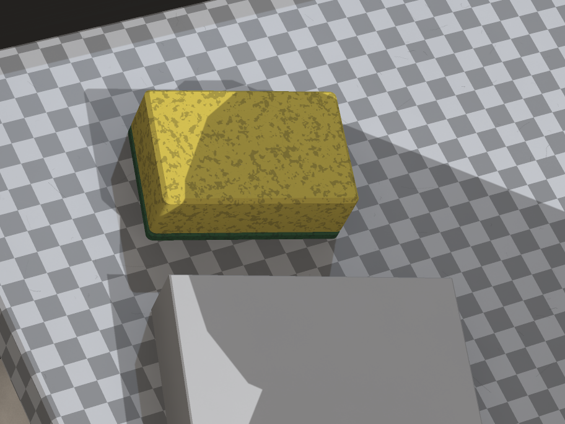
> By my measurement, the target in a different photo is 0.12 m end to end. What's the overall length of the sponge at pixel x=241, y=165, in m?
0.11 m
